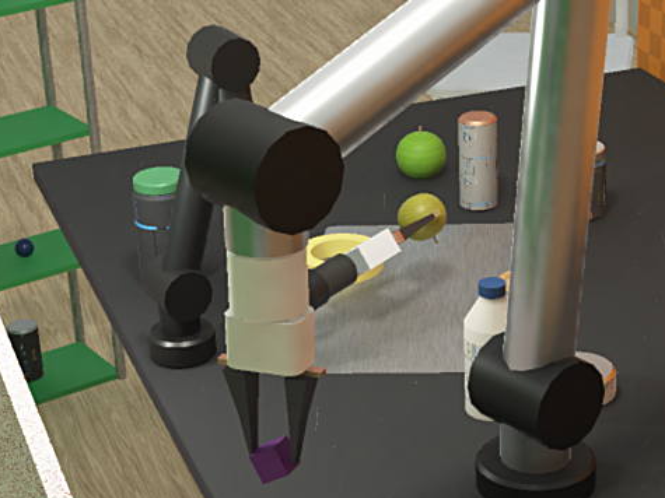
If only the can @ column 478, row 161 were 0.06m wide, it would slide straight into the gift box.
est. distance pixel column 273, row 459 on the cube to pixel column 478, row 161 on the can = 1m
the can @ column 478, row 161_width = 0.05m
